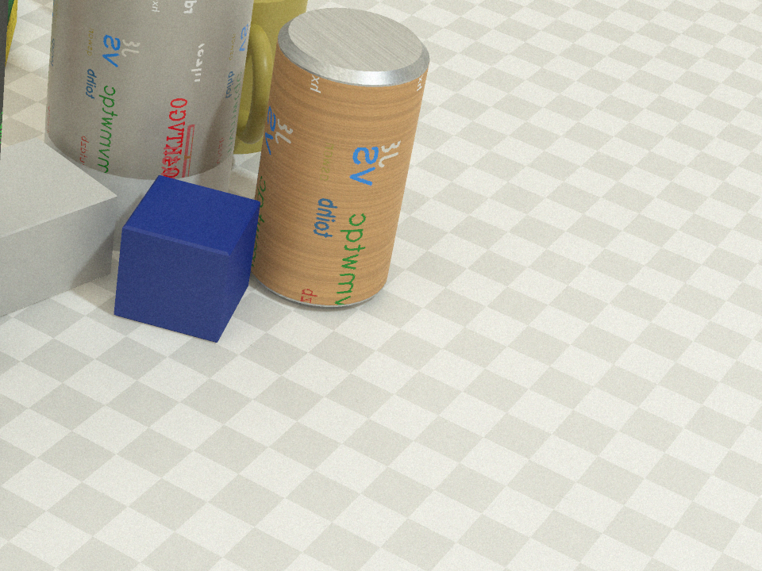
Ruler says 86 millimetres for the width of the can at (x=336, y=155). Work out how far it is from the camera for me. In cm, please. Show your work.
Real size ≈ 8.6 cm (your figure)
Edges: (262, 144), (407, 172)
Size in the image = √((407 − 262)² + (172 − 144)²) = 148 px
Focal length ≈ 1860 px
Depth = focal length × real size / size in the image = 1860 × 8.6 / 148 = 108.1 cm
